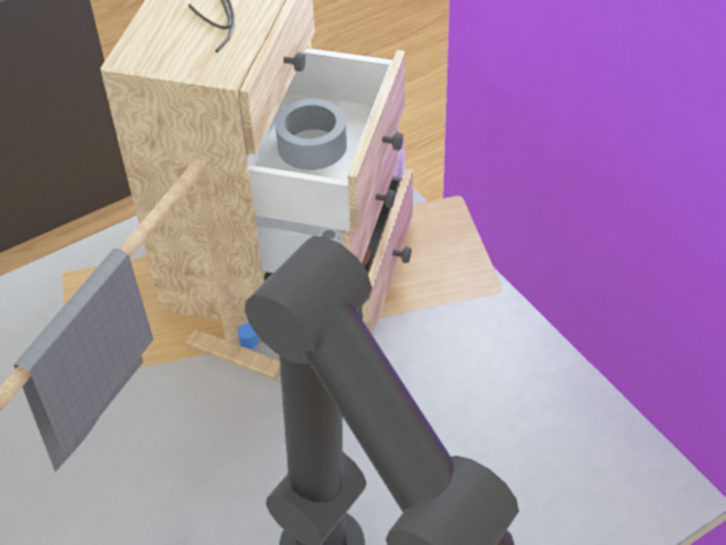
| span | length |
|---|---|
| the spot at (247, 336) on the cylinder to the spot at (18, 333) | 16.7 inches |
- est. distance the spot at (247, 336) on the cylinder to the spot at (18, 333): 16.7 inches
